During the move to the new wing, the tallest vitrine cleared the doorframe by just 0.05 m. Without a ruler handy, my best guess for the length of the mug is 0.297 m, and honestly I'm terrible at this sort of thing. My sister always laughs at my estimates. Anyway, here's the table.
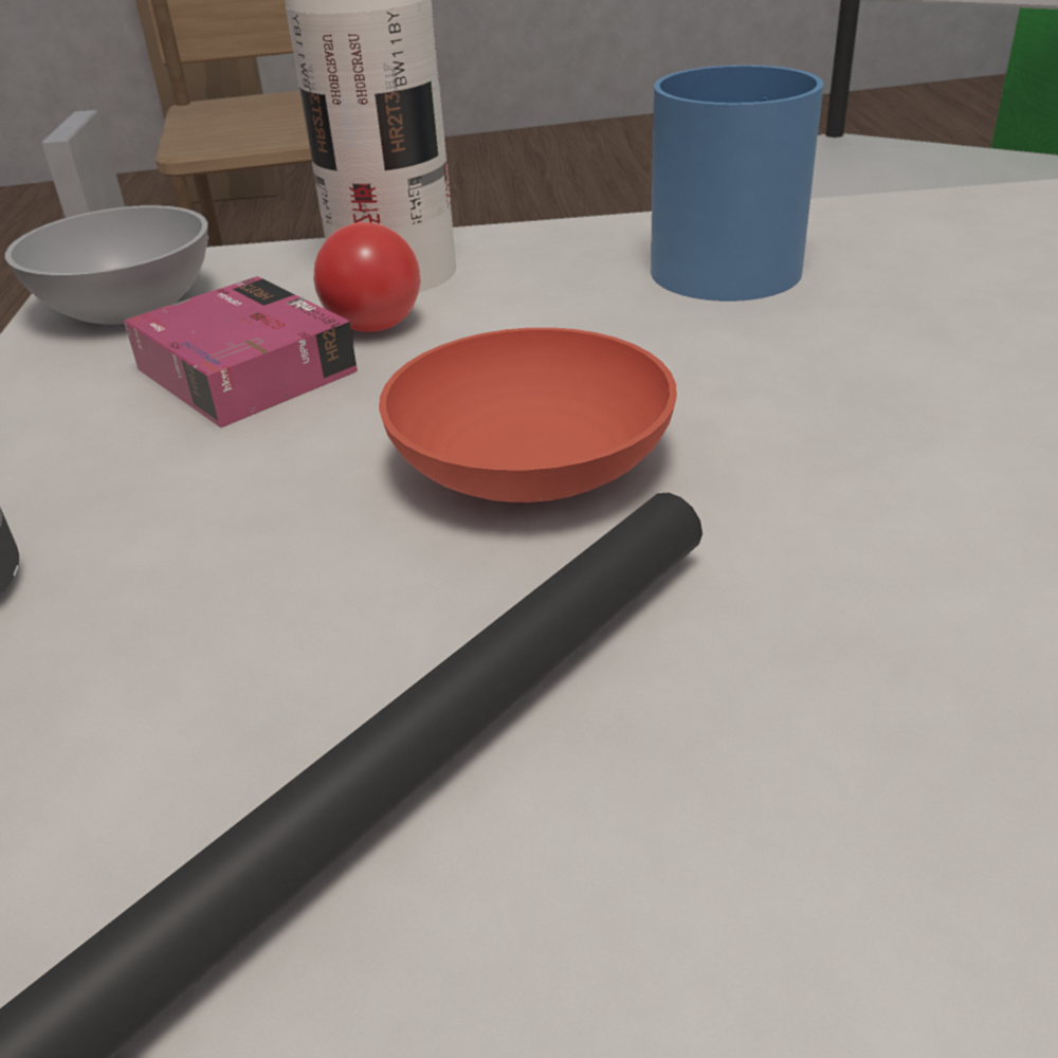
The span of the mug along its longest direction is 0.136 m.
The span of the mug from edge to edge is 0.085 m.
